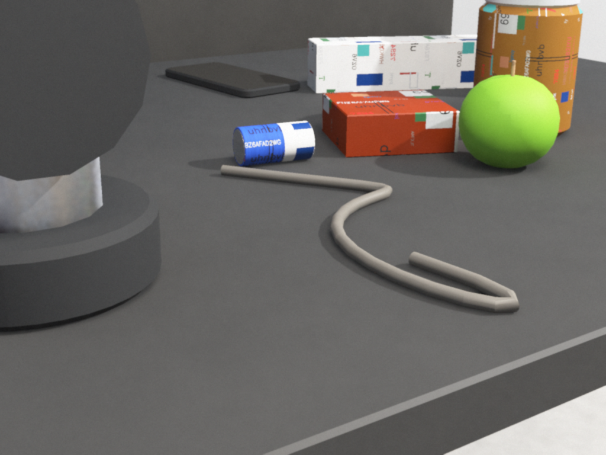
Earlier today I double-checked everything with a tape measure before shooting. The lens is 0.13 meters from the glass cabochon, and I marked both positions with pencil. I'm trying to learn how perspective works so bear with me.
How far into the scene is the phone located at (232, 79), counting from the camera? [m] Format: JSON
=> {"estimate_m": 0.85}
